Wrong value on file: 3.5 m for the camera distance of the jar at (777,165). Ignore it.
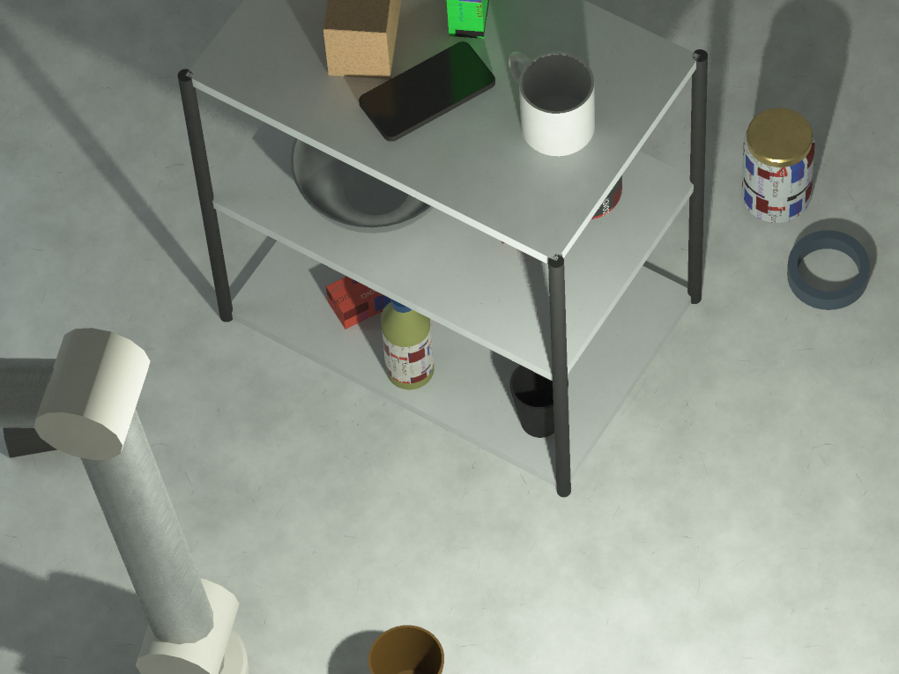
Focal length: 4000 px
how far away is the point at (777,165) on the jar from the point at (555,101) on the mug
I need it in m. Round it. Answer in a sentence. The point at (555,101) on the mug and the point at (777,165) on the jar are 0.5 m apart.
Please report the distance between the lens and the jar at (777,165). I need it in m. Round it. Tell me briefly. The depth of the jar at (777,165) is 4.8 m.
